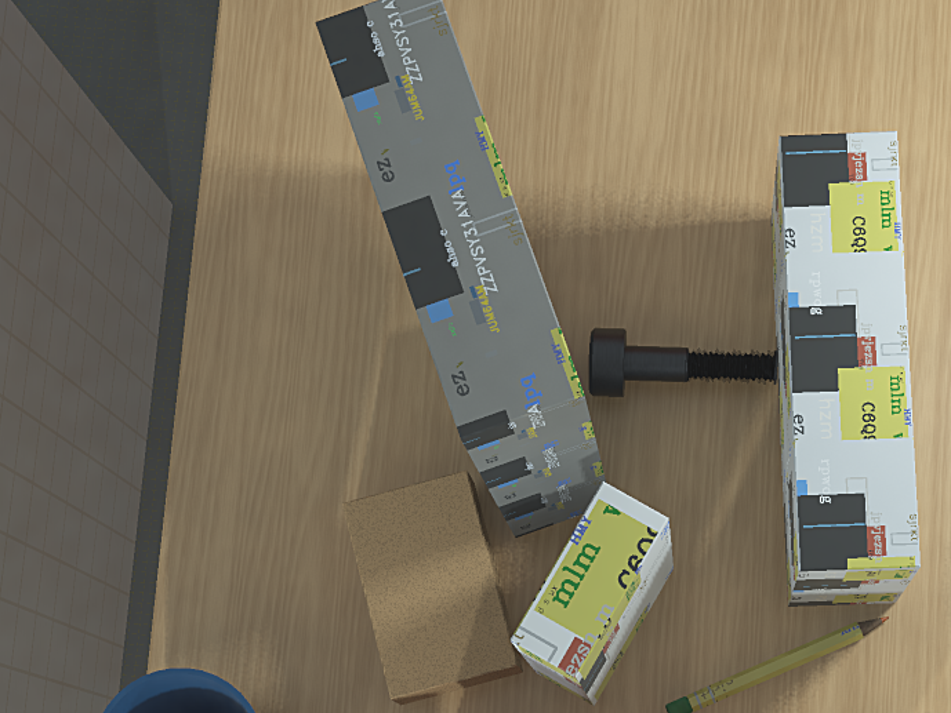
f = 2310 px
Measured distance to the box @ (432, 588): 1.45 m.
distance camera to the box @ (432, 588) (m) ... 1.45
